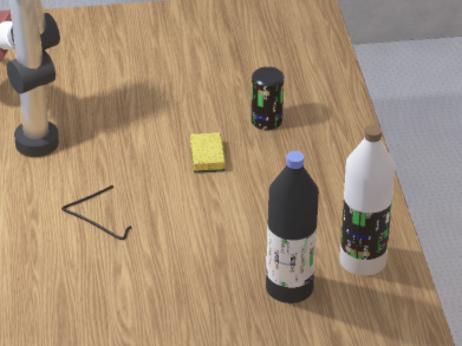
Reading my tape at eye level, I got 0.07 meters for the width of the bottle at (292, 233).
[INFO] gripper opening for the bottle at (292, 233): 0.07 meters
